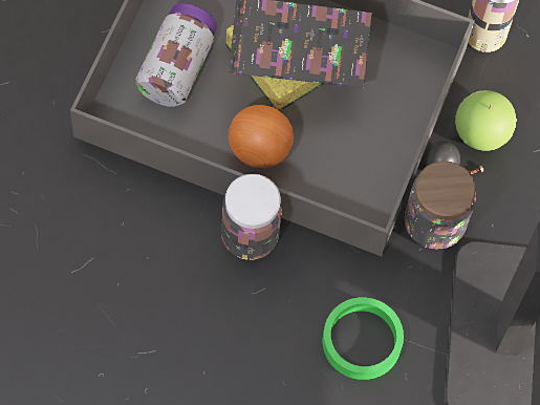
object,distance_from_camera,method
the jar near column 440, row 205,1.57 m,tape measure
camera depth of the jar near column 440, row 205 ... 1.57 m.
